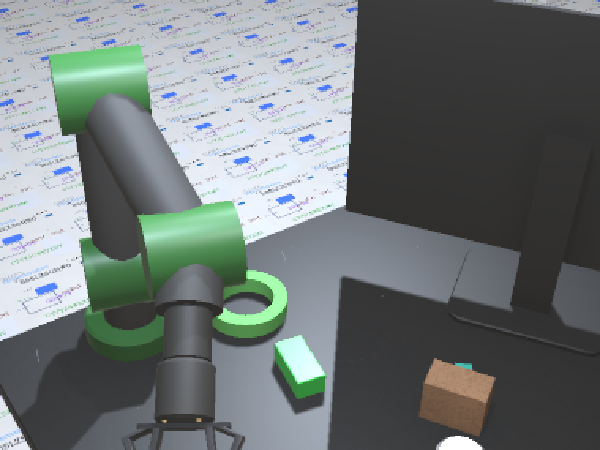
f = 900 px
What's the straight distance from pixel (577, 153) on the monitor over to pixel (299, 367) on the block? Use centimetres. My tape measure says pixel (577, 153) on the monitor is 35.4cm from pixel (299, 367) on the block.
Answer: 35.4cm.
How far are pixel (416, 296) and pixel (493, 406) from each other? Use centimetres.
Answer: 18cm.
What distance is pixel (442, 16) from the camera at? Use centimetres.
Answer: 89cm.
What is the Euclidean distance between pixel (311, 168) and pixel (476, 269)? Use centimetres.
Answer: 127.6cm.
